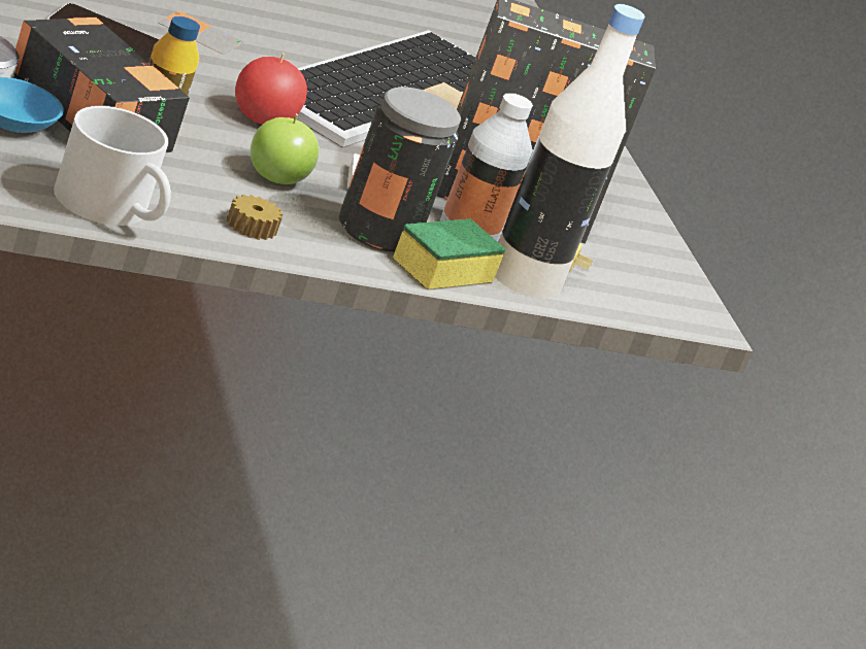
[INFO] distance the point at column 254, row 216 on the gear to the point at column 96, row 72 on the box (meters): 0.2
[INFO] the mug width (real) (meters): 0.1
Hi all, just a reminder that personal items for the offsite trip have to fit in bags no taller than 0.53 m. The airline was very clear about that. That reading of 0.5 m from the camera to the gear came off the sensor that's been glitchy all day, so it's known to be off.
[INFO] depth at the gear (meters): 2.4
